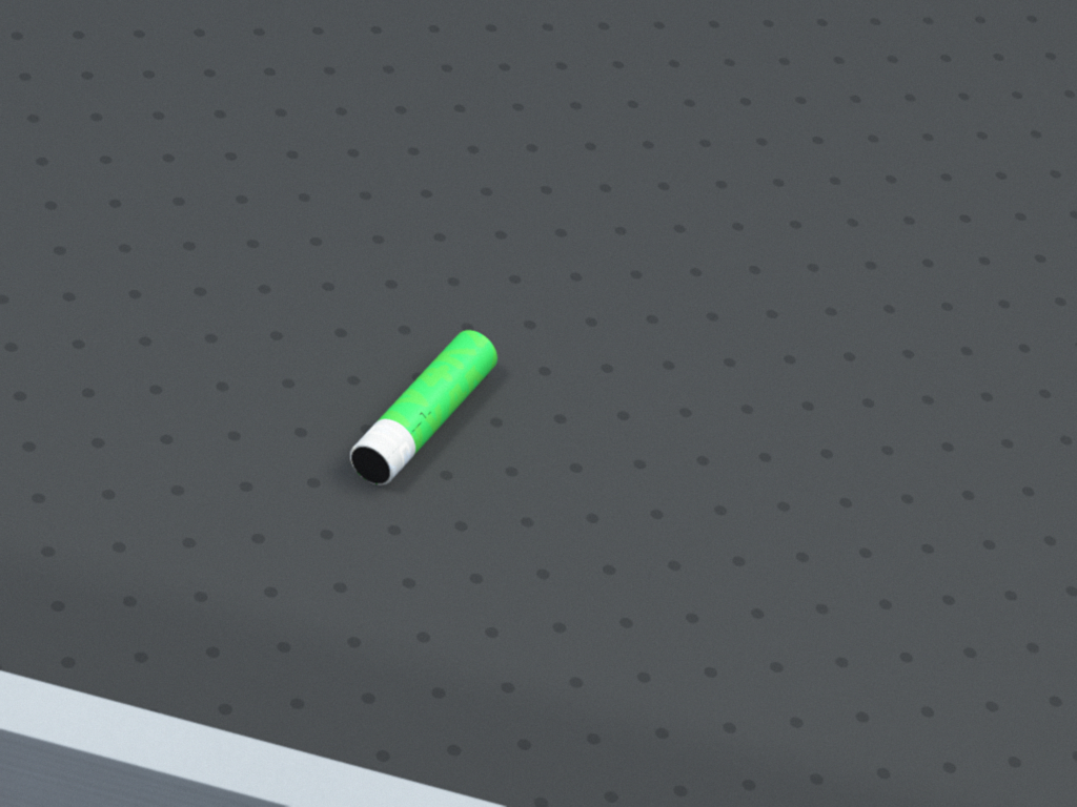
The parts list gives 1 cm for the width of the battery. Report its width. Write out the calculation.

True size: about 1.0 cm (as stated)
No estimate is needed, so the answer is 1.0 cm.
